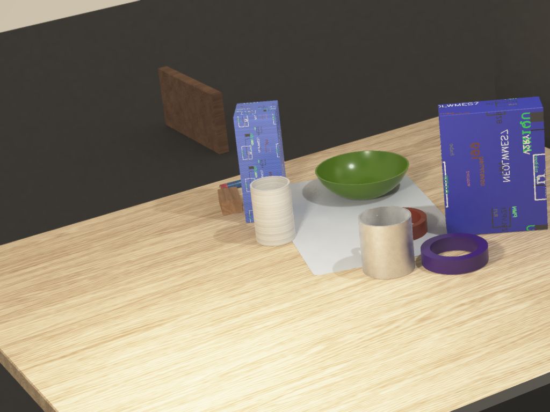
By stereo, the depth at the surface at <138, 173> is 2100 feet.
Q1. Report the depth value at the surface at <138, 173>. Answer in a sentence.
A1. 2100 feet can't be right. It looks like about 16.3 feet.

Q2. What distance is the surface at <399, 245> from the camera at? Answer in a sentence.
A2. The depth is 7.5 feet.

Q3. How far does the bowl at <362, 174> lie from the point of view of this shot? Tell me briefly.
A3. About 8.9 feet.

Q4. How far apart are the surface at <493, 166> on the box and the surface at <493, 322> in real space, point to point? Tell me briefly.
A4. roughly 1.1 feet

